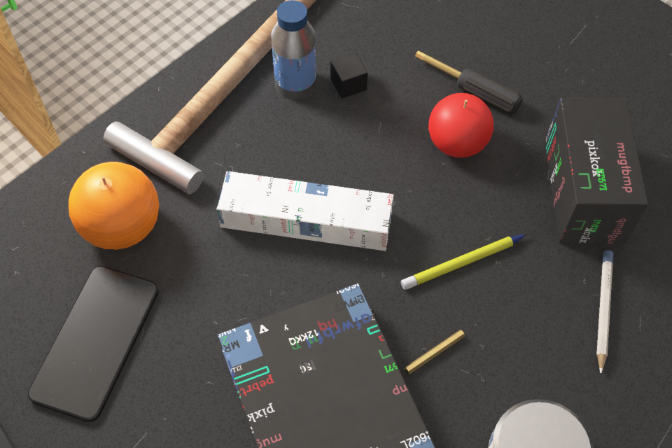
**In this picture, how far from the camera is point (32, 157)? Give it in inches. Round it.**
81 in

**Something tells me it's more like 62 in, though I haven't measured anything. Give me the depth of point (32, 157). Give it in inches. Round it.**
81 in

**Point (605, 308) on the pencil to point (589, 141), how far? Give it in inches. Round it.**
6 in

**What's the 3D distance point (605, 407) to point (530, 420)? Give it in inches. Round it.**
3 in

